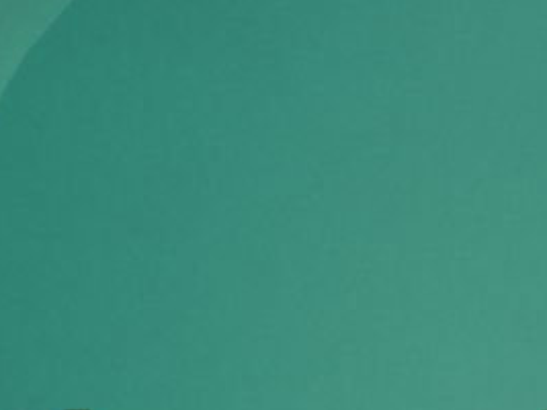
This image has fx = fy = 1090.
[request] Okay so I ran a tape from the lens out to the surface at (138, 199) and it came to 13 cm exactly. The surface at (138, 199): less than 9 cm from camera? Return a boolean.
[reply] false
